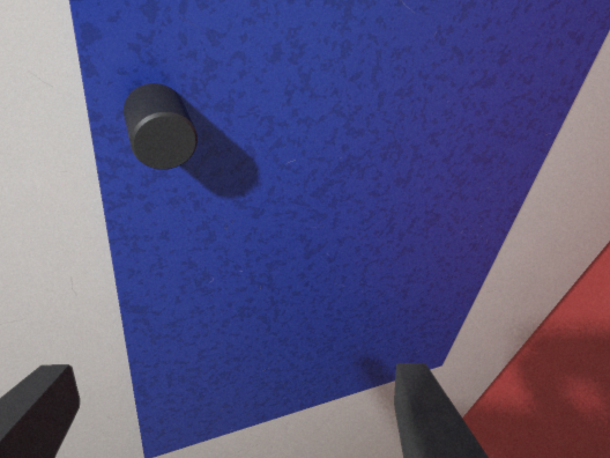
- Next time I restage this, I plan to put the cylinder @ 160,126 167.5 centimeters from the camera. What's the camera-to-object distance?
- 17.1 centimeters
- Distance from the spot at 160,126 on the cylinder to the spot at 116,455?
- 28 centimeters
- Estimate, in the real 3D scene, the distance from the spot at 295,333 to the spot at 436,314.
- 13 centimeters
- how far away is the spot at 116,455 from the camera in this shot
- 34.9 centimeters
